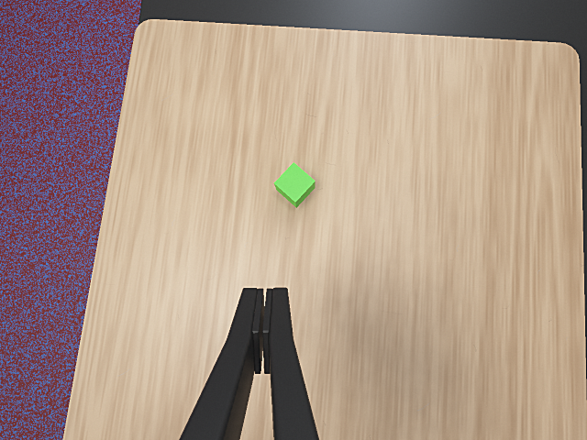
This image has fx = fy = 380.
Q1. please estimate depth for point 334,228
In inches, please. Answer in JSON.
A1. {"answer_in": 12.9}

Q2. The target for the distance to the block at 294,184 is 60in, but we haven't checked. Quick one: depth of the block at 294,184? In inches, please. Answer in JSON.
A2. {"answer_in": 12.2}

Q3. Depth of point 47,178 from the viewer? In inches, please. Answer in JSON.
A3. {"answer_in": 43.1}

